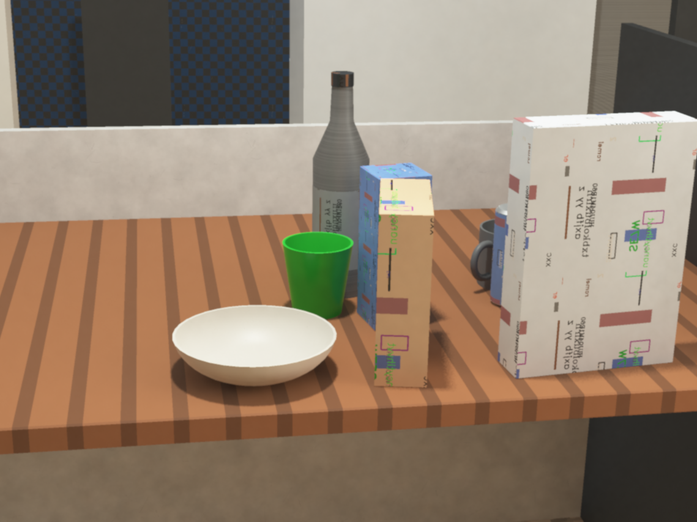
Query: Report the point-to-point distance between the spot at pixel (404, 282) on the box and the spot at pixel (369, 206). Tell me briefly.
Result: Around 20 cm.
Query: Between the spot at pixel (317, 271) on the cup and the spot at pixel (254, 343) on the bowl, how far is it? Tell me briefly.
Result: ~13 cm
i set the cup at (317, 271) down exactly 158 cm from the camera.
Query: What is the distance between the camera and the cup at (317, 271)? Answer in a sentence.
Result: That's 158 cm.
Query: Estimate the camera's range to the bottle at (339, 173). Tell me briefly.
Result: Depth: 164 cm.
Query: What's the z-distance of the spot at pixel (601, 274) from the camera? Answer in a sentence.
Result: The depth is 142 cm.
